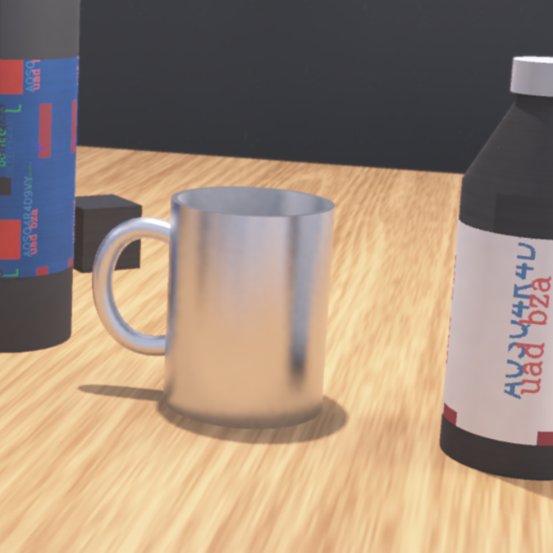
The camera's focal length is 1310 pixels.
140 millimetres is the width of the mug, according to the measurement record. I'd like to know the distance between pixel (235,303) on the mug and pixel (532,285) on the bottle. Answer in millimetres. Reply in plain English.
The segment joining pixel (235,303) on the mug and pixel (532,285) on the bottle has a length of 157 millimetres.
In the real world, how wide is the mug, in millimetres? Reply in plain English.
Edge to edge, the mug spans 140 millimetres.
